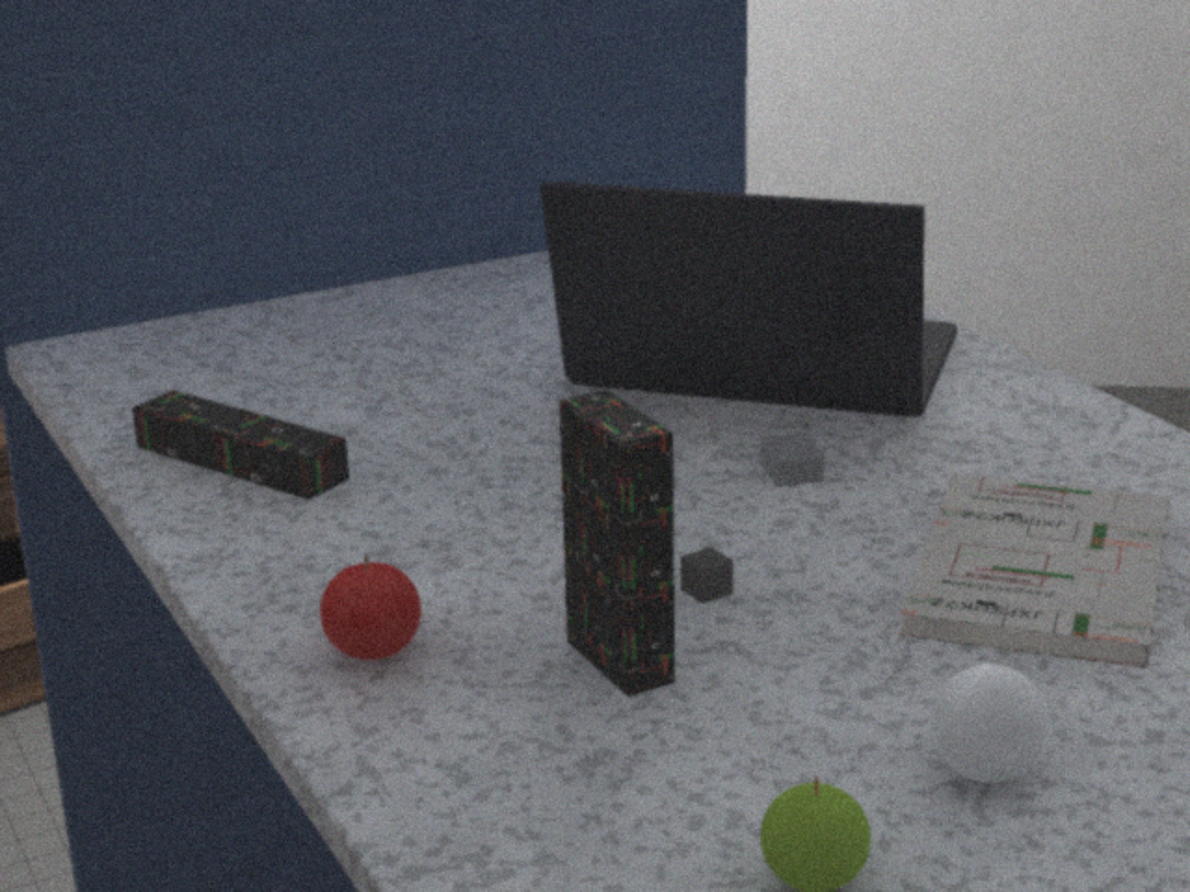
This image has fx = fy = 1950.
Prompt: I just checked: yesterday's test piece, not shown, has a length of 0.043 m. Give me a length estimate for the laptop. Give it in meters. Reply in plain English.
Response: around 0.32 m

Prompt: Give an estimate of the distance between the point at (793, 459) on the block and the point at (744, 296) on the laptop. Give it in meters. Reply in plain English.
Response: Roughly 0.18 m.

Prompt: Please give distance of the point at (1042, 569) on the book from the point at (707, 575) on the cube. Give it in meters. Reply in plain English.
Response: I'd say 0.24 m.

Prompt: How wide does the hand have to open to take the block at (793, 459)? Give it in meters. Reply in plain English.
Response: Close to 0.05 m.

